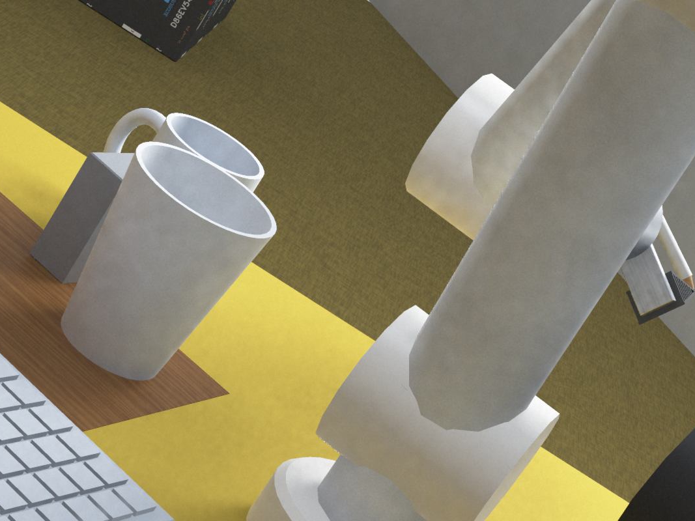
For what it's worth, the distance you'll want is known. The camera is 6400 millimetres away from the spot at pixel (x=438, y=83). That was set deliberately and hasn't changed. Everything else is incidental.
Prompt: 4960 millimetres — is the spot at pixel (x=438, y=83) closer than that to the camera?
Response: No.

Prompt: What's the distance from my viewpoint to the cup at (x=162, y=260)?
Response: That's 1264 millimetres.

